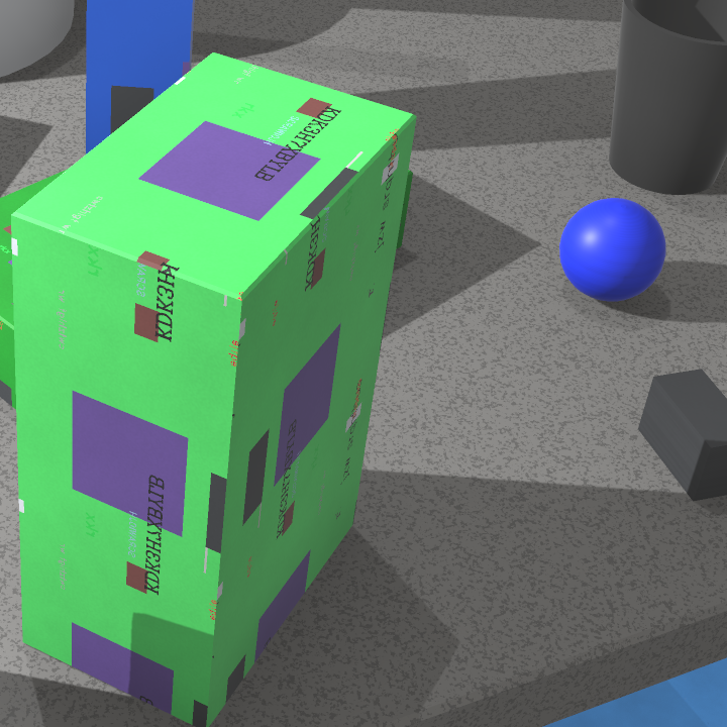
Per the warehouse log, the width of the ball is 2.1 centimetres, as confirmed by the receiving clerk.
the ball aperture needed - 2.1 centimetres
